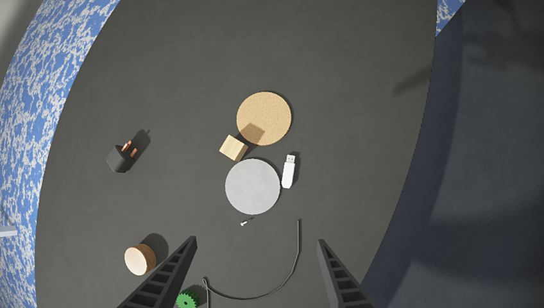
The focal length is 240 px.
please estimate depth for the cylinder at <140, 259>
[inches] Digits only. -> 13.6
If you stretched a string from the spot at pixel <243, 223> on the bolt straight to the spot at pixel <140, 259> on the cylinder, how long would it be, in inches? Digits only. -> 8.1
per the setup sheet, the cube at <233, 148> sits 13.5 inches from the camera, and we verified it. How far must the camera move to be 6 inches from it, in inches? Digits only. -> 7.5
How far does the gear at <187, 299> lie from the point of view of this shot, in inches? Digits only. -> 13.1
